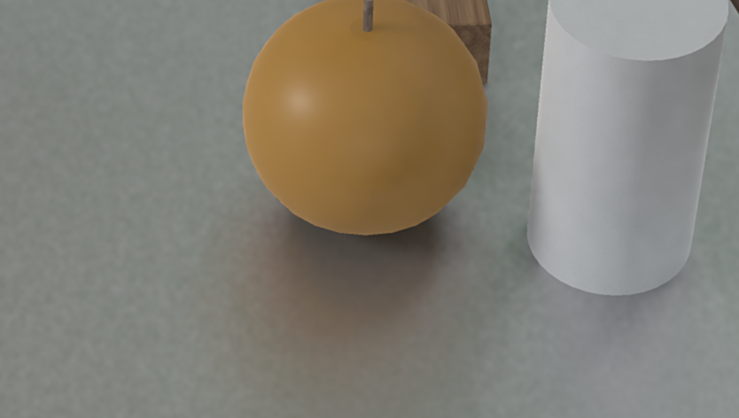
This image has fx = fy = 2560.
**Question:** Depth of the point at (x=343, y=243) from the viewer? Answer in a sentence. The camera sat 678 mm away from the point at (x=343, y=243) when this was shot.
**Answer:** The distance between the lens and the point at (x=343, y=243) is 678 mm.

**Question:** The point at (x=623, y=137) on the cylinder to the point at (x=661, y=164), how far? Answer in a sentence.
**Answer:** Going straight from the point at (x=623, y=137) on the cylinder to the point at (x=661, y=164) covers 14 mm.

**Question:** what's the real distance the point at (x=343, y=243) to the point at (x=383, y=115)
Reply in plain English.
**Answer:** Straight-line distance, the point at (x=343, y=243) to the point at (x=383, y=115): 52 mm.

